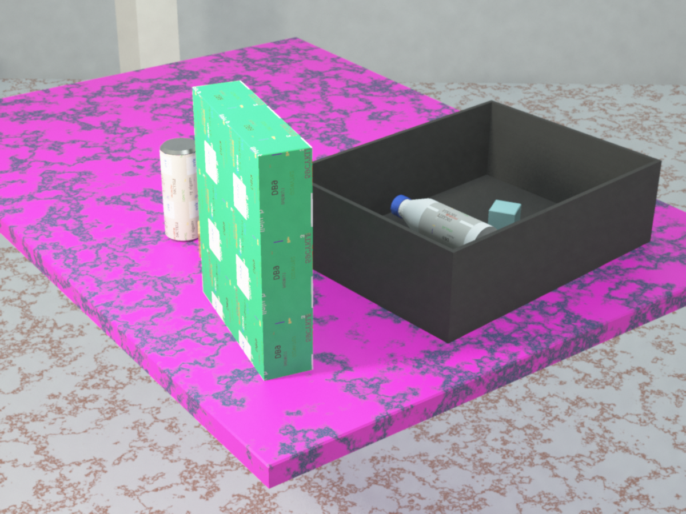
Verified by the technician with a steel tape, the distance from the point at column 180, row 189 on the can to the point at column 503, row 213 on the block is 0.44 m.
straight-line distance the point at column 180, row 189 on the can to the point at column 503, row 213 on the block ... 0.44 m.
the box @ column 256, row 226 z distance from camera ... 1.27 m.
